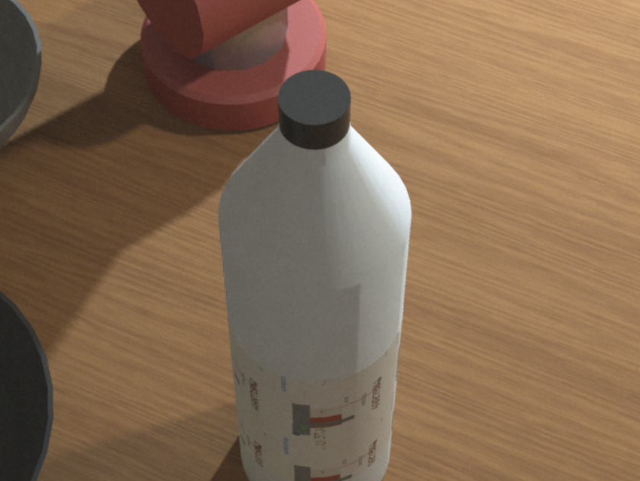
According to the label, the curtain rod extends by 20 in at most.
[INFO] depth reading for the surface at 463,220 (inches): 36.5
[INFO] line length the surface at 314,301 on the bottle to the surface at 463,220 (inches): 12.7
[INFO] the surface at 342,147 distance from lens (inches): 23.1
